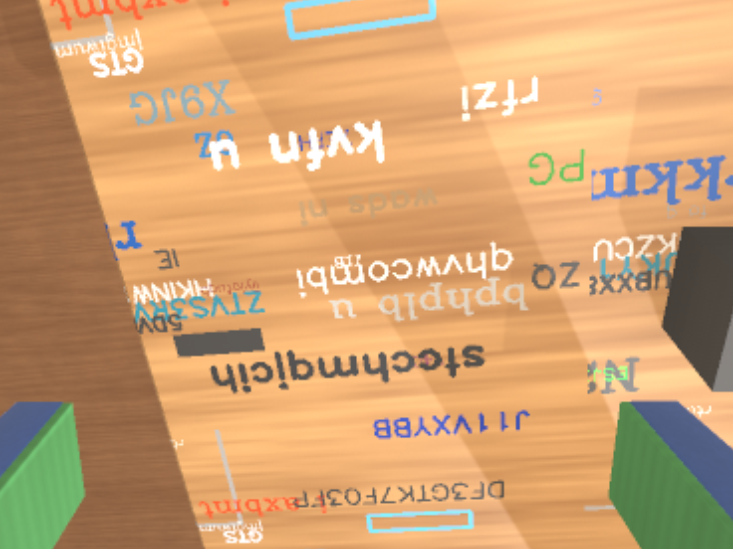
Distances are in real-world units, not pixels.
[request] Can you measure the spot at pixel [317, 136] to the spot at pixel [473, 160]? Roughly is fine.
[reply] About 2 inches.
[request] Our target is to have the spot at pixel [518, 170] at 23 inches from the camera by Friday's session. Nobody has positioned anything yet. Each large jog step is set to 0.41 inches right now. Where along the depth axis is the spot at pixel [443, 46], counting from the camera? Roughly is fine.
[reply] About 8 inches.
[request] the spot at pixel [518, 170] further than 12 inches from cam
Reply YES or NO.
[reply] NO.
